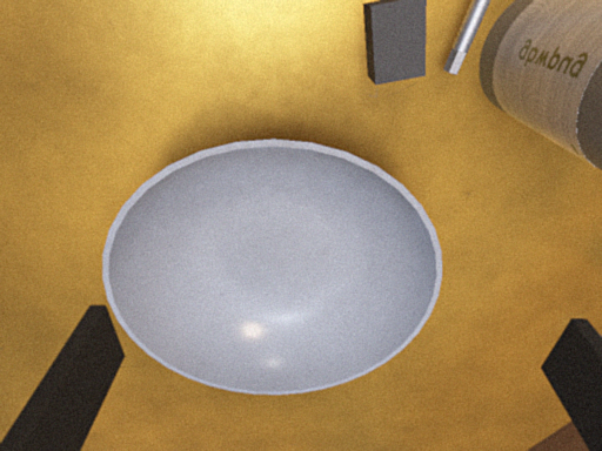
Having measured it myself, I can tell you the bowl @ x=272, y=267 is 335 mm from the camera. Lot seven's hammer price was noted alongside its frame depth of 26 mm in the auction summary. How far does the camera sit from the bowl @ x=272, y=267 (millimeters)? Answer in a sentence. Relative to the camera, the bowl @ x=272, y=267 sits at a depth of 335 mm.
